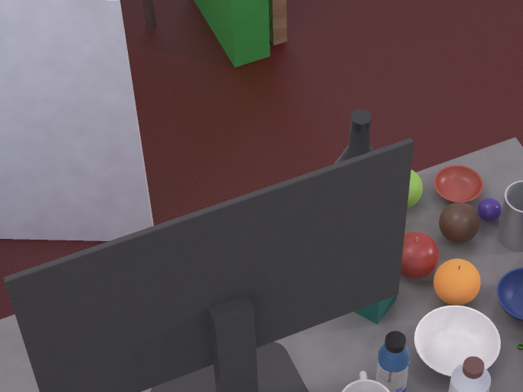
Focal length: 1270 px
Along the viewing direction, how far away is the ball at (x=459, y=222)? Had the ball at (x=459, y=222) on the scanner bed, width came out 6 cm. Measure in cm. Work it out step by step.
Actual size = 6.0 cm (your figure)
Opposite edges: (439, 222), (479, 222)
Size in the image = 479 - 439 = 40 px
Depth = focal length * actual size / size in the image = 1270 * 6.0 / 40 = 190.5 cm
